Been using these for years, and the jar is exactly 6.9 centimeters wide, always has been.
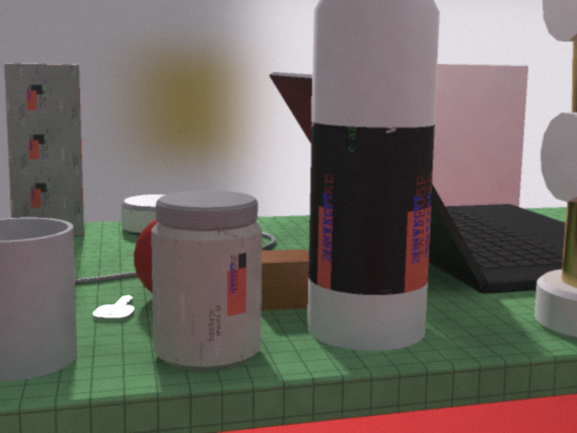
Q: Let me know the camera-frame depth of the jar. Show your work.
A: Physical span = 6.9 cm (from the question)
Edges: (152, 281), (261, 281)
Span in the image = 261 − 152 = 109 px
Focal length ≈ 750 px
Depth = focal length × physical span ÷ span in the image = 750 × 6.9 ÷ 109 = 47.5 cm
